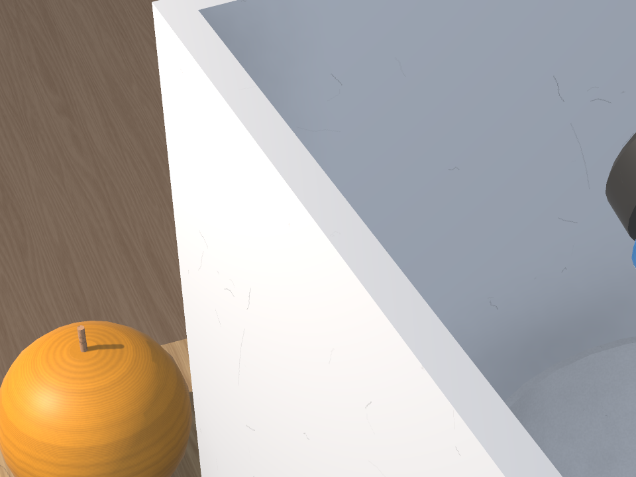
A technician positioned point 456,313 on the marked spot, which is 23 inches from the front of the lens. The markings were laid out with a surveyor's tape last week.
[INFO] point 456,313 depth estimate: 23 inches
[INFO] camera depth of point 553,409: 23 inches
